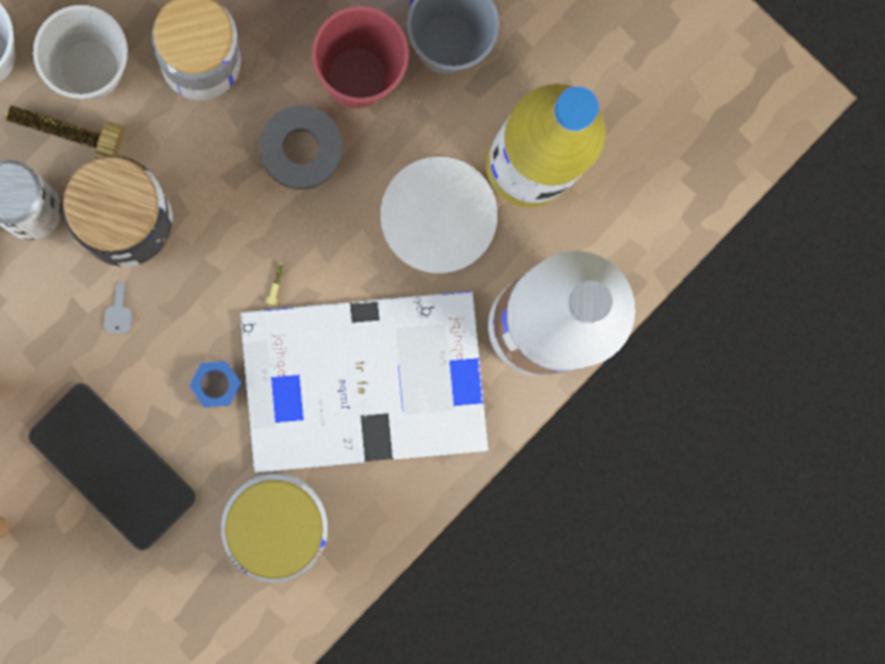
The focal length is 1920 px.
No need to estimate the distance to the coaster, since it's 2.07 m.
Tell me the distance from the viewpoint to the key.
roughly 2.06 m
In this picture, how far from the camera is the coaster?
2.07 m
